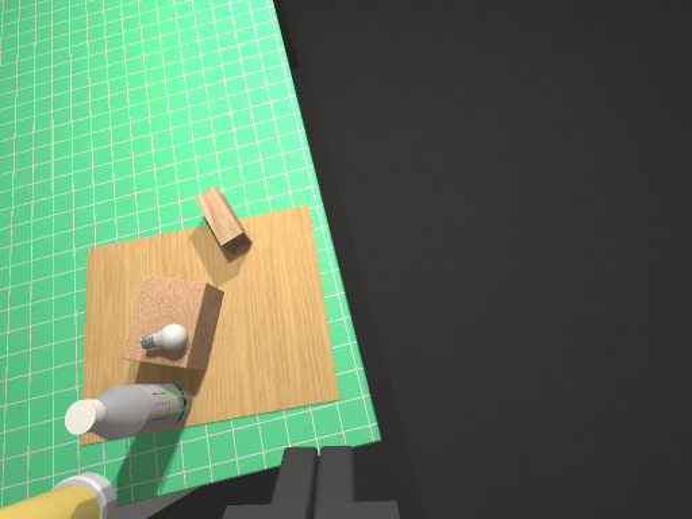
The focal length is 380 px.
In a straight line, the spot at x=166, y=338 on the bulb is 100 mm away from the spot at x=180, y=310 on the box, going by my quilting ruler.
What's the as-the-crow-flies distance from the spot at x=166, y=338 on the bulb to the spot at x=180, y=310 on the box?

100 mm

